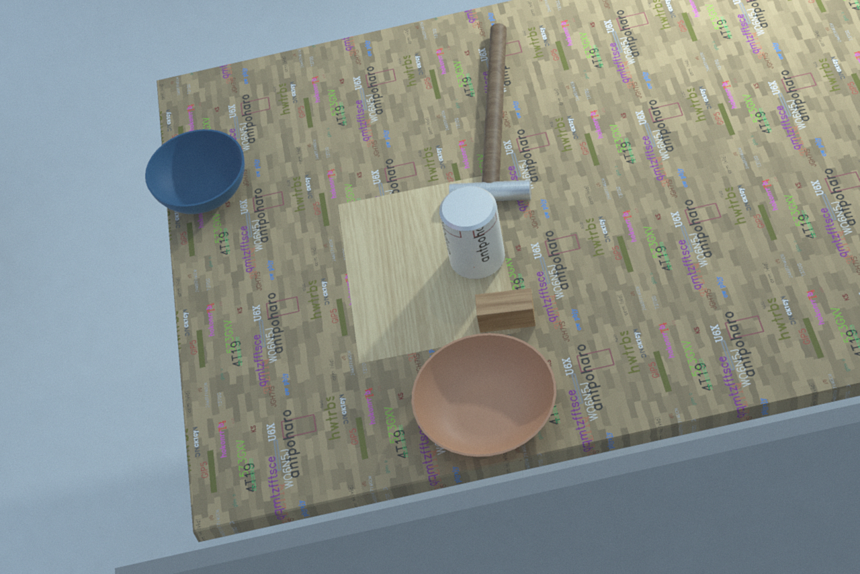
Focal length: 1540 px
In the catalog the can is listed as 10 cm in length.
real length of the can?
10 cm
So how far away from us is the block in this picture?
Approx. 156 cm
